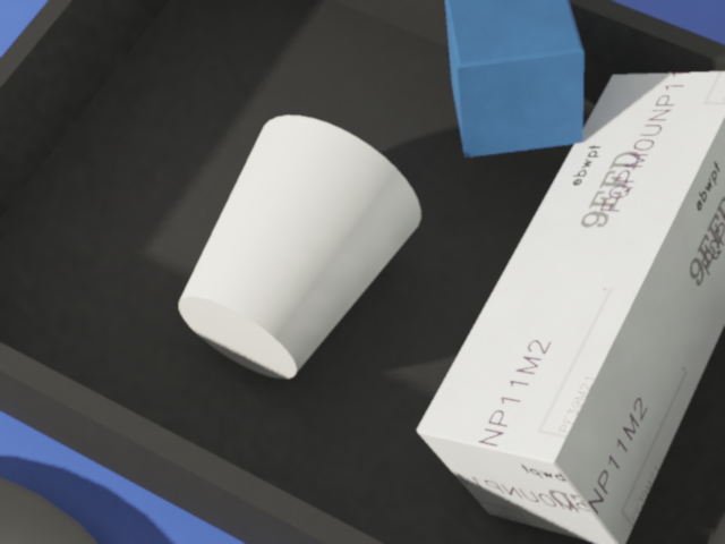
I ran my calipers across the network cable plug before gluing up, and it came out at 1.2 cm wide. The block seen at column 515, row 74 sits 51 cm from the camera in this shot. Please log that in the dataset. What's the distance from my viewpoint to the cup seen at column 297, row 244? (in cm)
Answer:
about 50 cm
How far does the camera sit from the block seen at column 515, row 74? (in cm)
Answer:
51 cm
